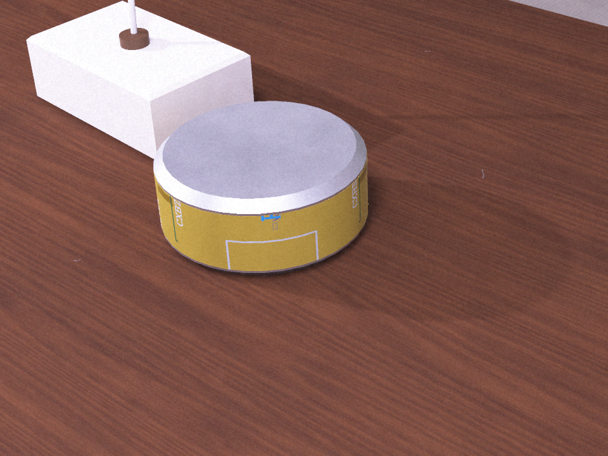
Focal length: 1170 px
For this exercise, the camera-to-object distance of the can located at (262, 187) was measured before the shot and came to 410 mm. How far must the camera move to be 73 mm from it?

337 mm

